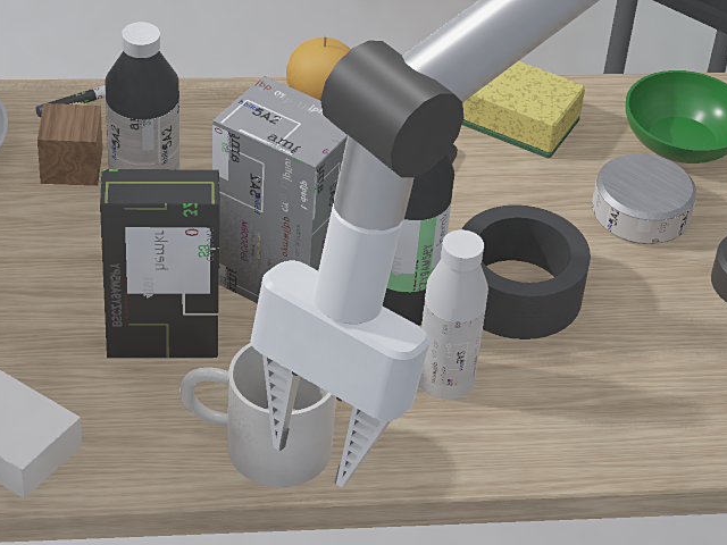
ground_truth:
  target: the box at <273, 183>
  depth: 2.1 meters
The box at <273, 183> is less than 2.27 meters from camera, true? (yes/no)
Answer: yes
